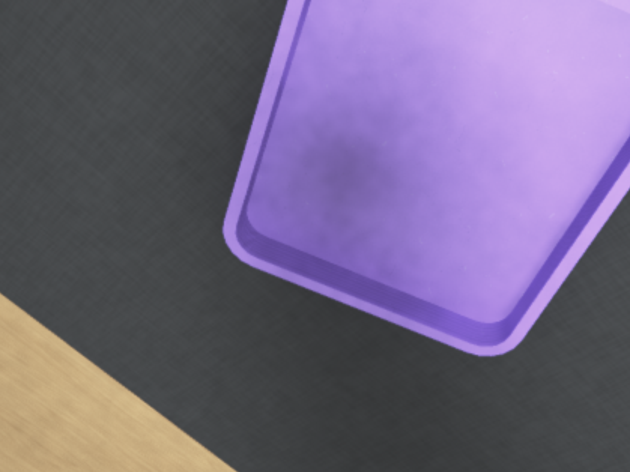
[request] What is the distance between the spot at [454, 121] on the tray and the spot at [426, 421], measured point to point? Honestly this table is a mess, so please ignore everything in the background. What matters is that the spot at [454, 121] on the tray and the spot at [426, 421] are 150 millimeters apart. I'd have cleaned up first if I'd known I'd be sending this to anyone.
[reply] I'll go with the given 150 millimeters.
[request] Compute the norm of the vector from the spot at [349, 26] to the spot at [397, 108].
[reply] Straight line: 31 millimeters.
